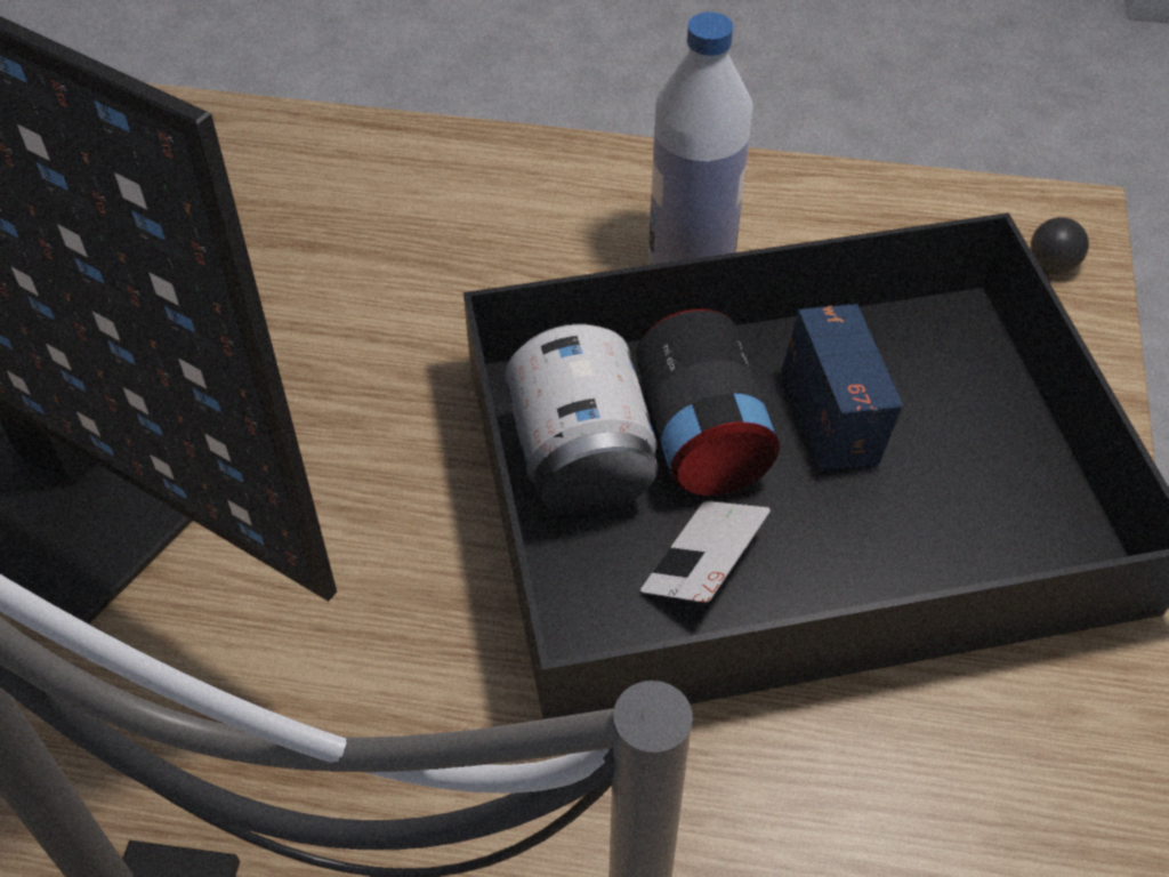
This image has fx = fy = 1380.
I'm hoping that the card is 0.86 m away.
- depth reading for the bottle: 0.952 m
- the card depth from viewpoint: 0.888 m
